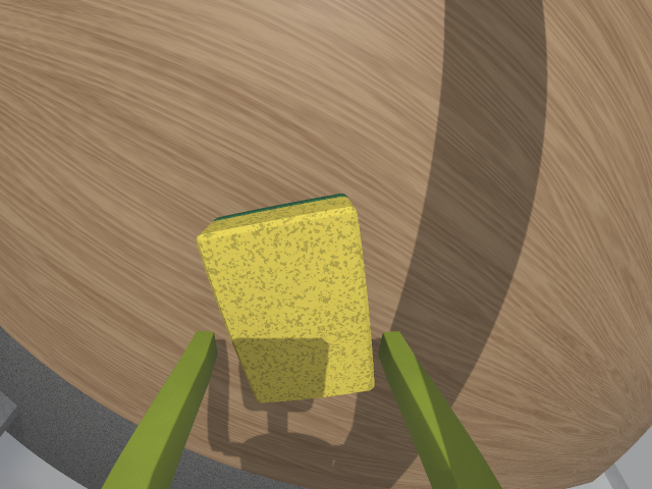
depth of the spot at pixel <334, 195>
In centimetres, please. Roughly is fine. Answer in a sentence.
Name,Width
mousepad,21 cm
The spot at pixel <334, 195> is at a depth of 14 cm.
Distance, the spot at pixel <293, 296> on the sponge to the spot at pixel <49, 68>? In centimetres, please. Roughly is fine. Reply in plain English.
Straight-line distance, the spot at pixel <293, 296> on the sponge to the spot at pixel <49, 68>: 19 cm.
